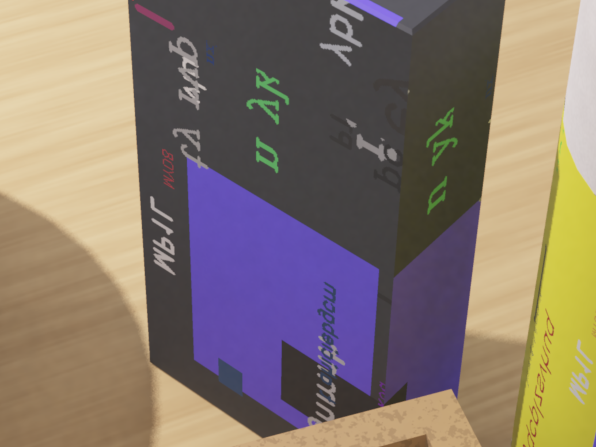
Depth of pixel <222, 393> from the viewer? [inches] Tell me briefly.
21.2 inches.
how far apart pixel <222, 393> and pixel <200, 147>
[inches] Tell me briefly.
That's roughly 3.7 inches.
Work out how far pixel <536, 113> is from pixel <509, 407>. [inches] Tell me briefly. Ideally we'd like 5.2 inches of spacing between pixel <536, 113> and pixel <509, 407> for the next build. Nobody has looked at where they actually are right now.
Estimated: 5.1 inches.
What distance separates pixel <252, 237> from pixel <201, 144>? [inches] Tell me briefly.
Roughly 1.1 inches.
